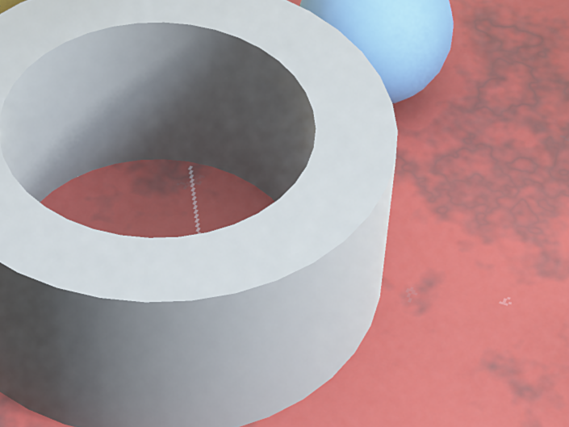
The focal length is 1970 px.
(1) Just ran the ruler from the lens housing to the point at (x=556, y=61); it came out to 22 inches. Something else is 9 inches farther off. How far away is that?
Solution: 31 inches
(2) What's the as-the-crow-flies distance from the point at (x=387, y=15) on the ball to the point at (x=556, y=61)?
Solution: Around 2.7 inches
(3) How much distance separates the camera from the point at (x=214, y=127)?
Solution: Around 20.2 inches
